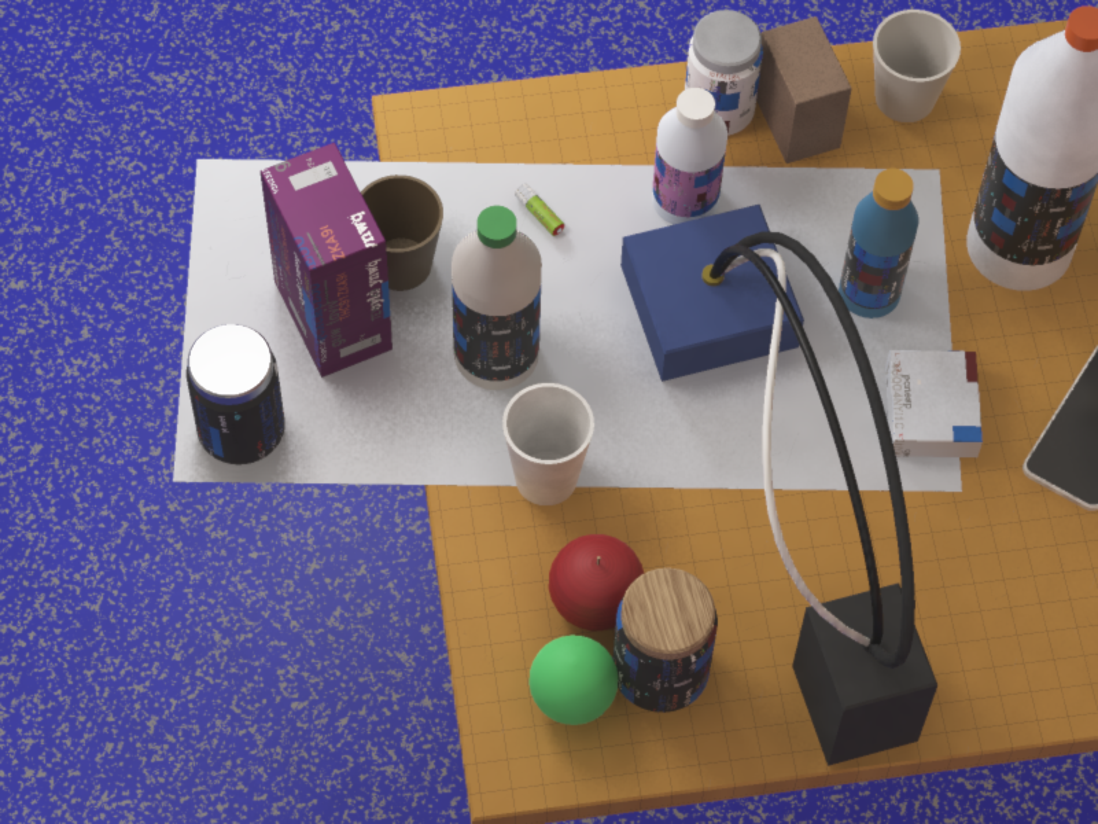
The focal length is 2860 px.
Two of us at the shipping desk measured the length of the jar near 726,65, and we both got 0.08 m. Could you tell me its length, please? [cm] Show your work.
Real span ≈ 8.0 cm (from the question)
Answer: 8.0 cm
